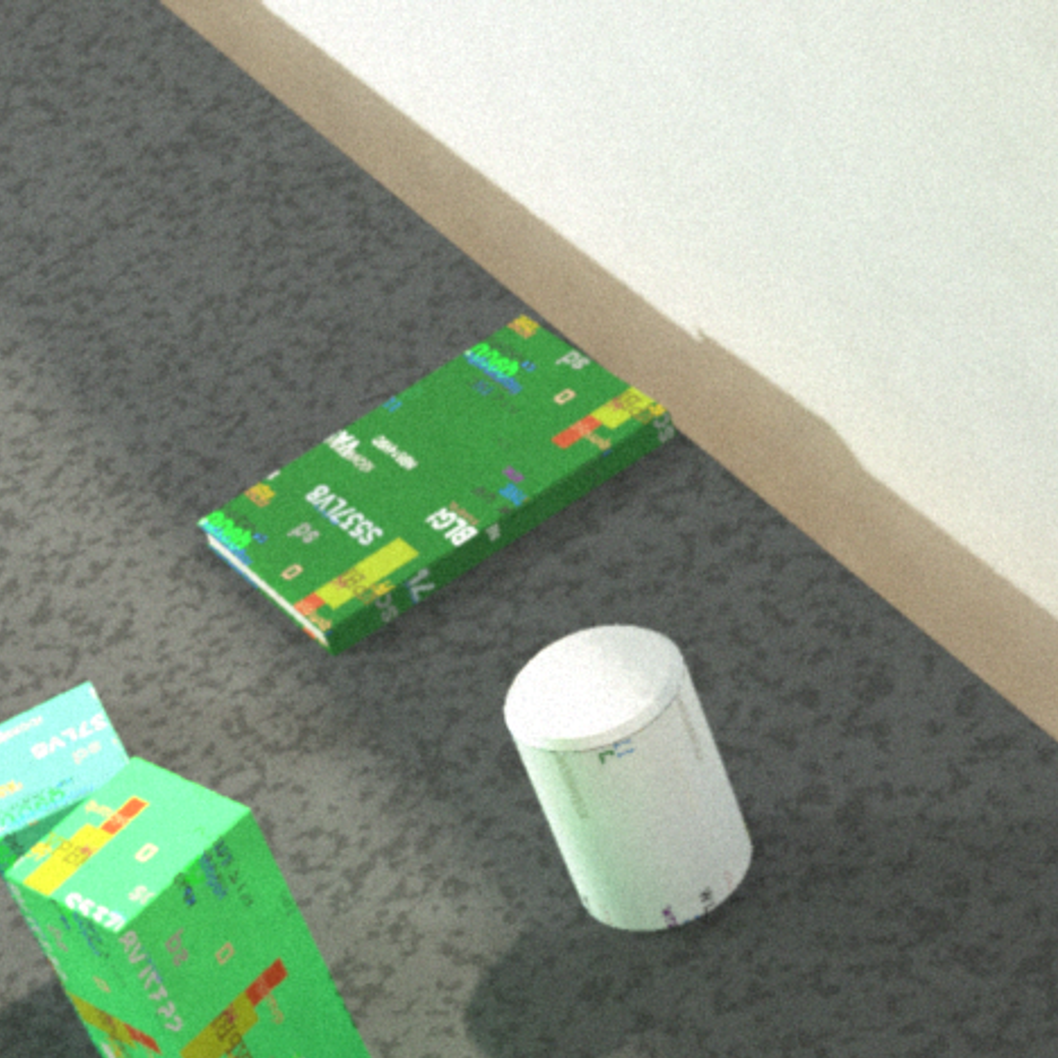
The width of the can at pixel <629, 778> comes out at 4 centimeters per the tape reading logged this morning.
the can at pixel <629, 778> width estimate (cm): 4
